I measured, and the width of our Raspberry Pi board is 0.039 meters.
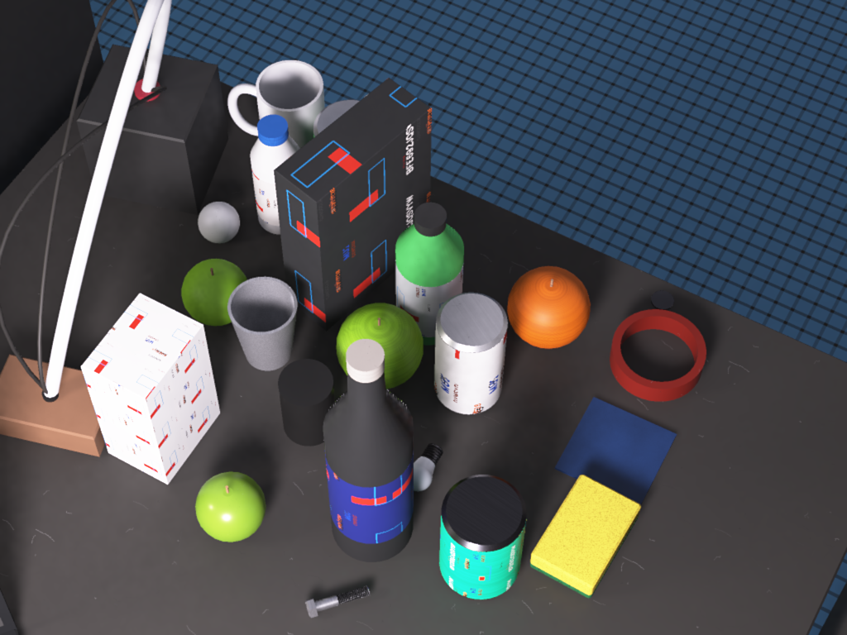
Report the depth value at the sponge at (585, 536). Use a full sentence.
The z-distance from the camera to the sponge at (585, 536) is 1.51 meters.
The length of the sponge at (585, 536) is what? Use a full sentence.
The overall length of the sponge at (585, 536) works out to 0.1 meters.
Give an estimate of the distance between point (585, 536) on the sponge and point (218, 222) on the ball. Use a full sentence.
Between point (585, 536) on the sponge and point (218, 222) on the ball, the distance is 0.49 meters.
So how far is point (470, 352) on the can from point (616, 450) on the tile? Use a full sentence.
Measured in 3D, the distance from point (470, 352) on the can to point (616, 450) on the tile is 0.19 meters.
